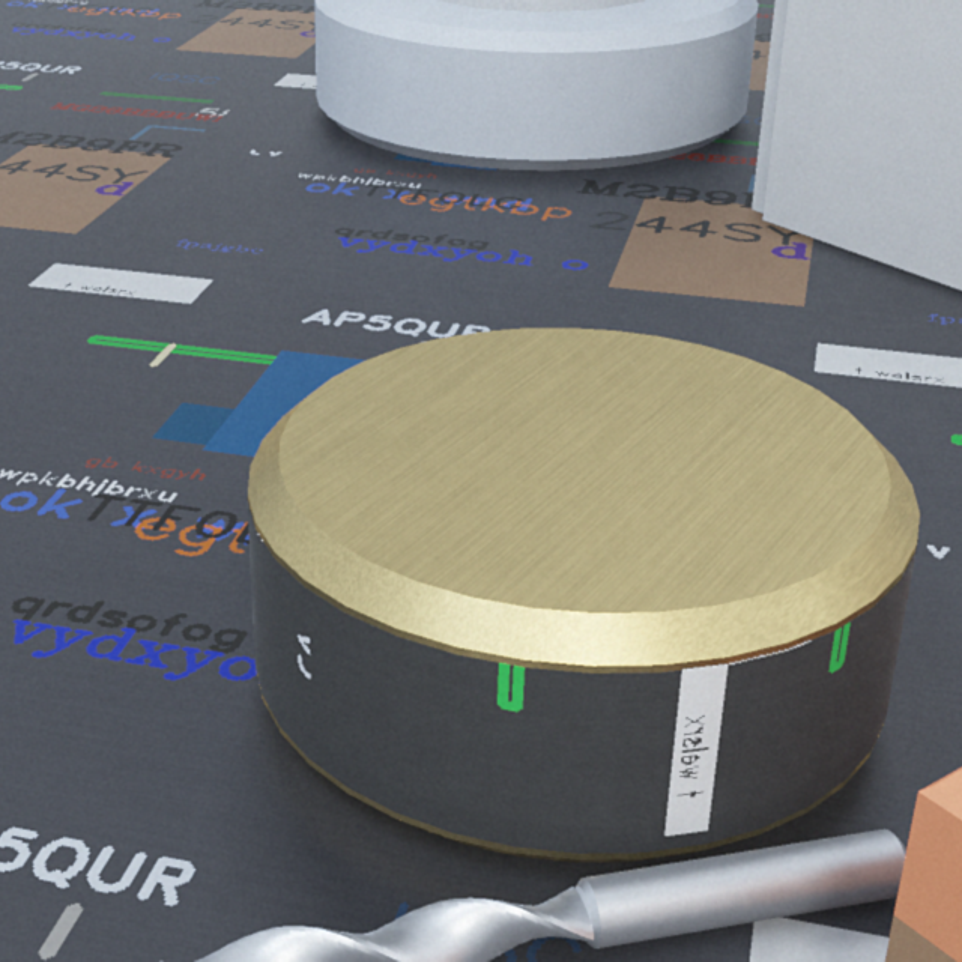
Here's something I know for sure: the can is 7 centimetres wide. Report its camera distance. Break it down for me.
True size = 7.0 cm (as stated)
Edge pixels: (249, 560), (901, 629)
Size in the image = √((901 - 249)² + (629 - 560)²) = 656 px
Focal length ≈ 1650 px
Depth = focal length × true size / size in the image = 1650 × 7.0 / 656 = 17.6 cm
